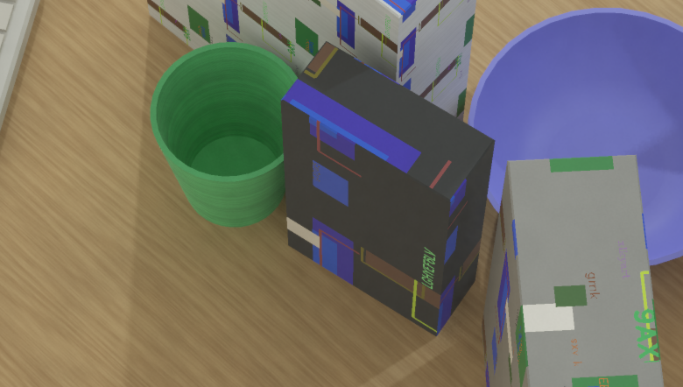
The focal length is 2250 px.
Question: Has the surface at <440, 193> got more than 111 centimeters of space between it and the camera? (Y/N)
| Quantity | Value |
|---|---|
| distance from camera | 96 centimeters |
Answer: N

